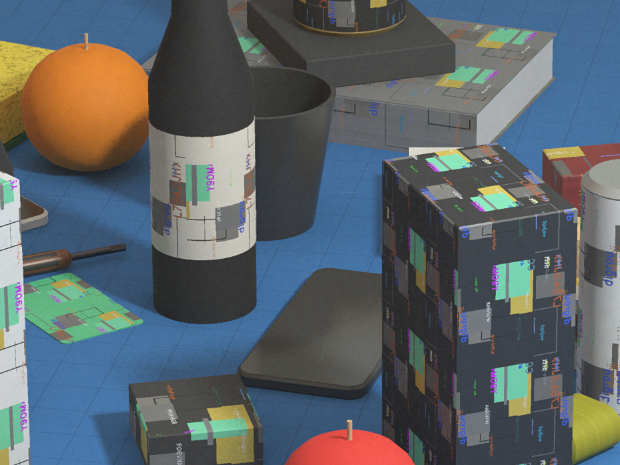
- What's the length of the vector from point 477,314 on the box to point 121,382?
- 0.9 feet
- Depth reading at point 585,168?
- 7.4 feet
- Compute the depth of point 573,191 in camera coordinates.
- 7.4 feet
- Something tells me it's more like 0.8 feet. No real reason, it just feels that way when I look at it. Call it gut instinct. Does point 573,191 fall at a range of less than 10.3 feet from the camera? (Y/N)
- Y
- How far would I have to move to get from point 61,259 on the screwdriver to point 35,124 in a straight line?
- 0.5 feet
